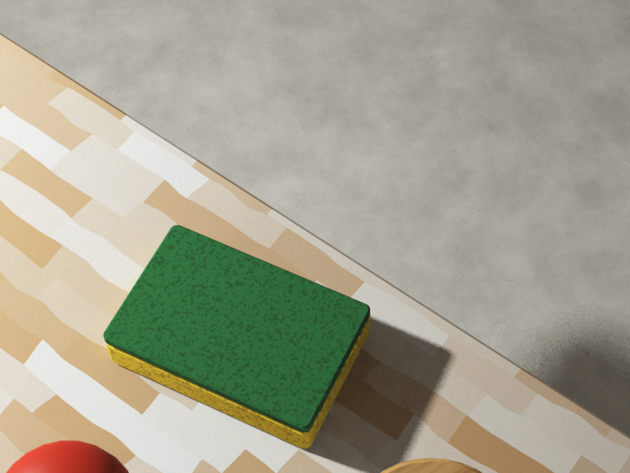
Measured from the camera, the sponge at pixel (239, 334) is 57.2 cm away.
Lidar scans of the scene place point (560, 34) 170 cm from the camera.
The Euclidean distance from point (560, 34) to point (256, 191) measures 48.4 cm.
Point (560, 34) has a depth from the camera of 170 cm.
